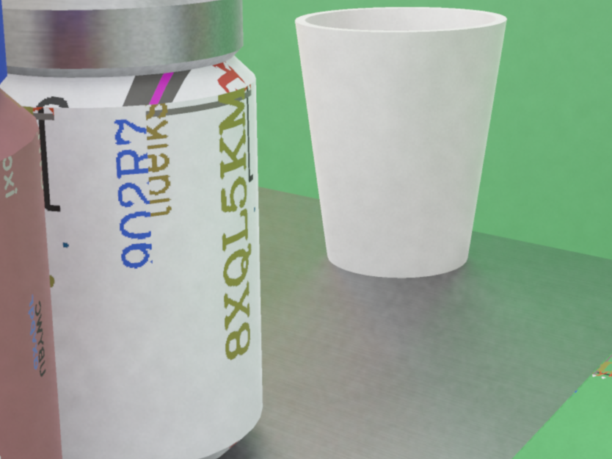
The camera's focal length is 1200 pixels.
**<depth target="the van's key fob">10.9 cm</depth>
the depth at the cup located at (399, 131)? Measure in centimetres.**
36.1 cm

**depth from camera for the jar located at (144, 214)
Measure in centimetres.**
23.2 cm

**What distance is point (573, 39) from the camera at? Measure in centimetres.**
76.7 cm

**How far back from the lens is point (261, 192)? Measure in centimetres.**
48.3 cm

